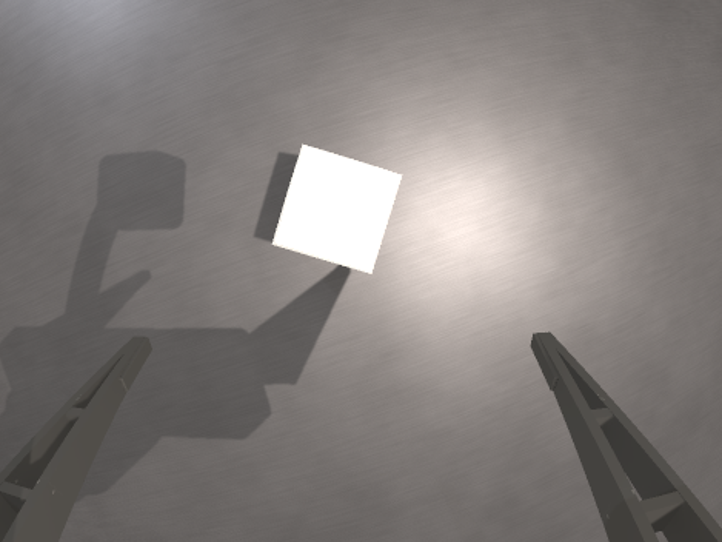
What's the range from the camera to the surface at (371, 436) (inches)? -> 9.7 inches
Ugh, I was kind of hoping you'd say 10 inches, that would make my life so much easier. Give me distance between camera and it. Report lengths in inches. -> 9.7 inches
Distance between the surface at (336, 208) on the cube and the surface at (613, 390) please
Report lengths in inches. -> 8.5 inches
